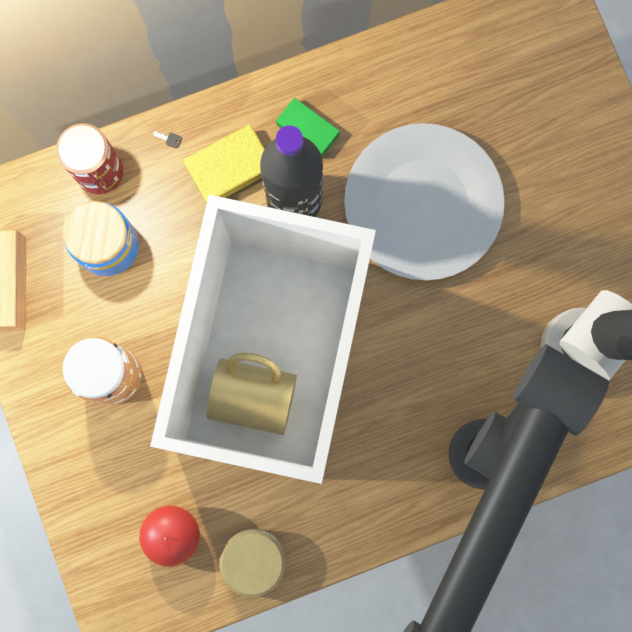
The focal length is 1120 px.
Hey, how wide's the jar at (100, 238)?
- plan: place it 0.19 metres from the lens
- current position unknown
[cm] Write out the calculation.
Distance ≈ 145.8 cm
Edge pixels: (72, 210), (128, 266)
Apparent size = √((128 - 72)² + (266 - 210)²) = 79 px
Physical size = distance × apparent size / focal length = 145.8 × 79 / 1120 = 10.3 cm
